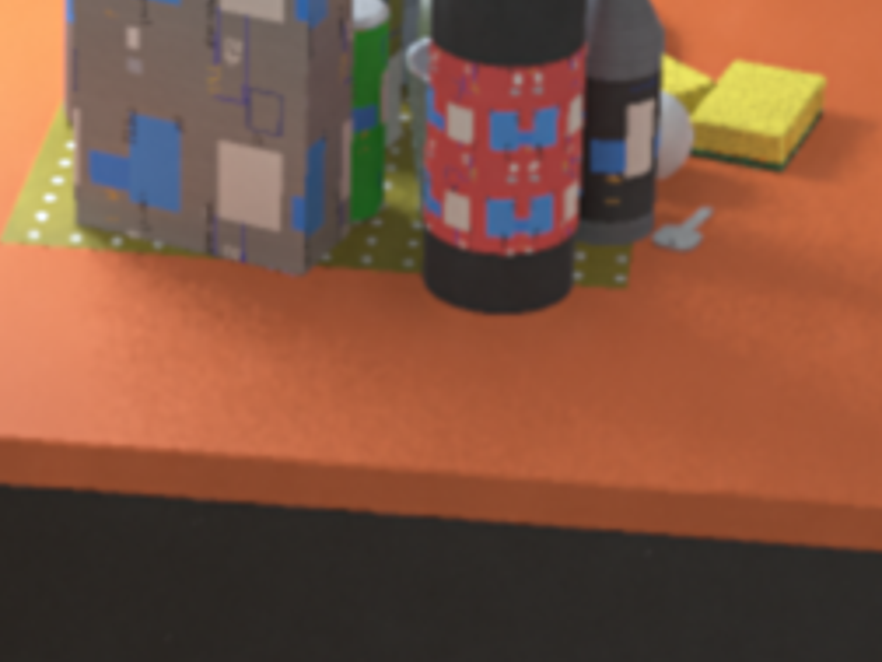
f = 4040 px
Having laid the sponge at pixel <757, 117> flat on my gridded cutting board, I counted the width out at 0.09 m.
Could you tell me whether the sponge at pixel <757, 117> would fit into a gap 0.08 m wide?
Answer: no
